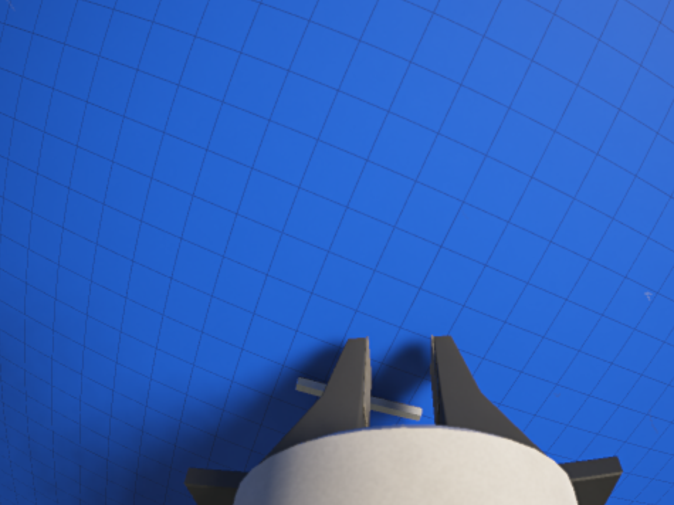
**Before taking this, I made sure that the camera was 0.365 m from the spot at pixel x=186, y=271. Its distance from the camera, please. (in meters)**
0.365 m from the camera.

